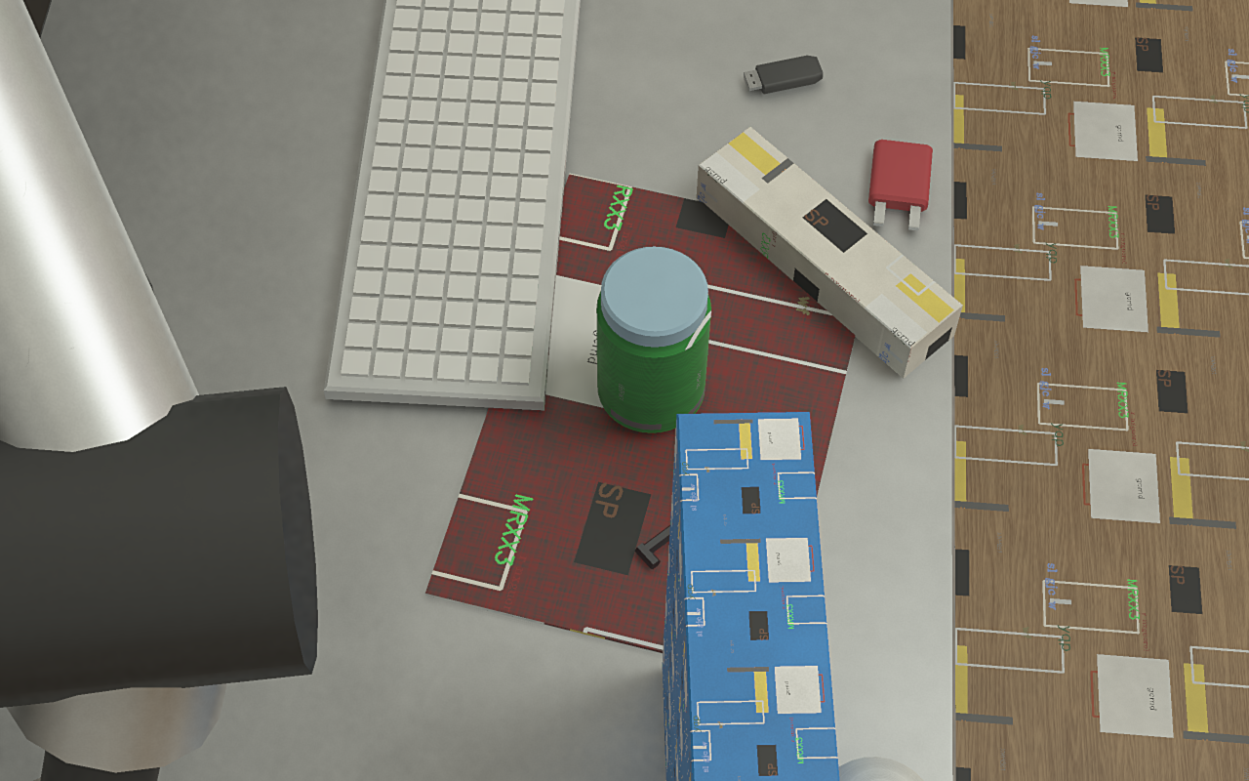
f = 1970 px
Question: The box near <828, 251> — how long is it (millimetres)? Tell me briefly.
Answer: The true length of the box near <828, 251>, not its pixel size, is 185 millimetres.

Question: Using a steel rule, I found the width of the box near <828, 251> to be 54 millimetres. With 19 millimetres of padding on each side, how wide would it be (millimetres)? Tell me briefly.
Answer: That would be 92 millimetres.

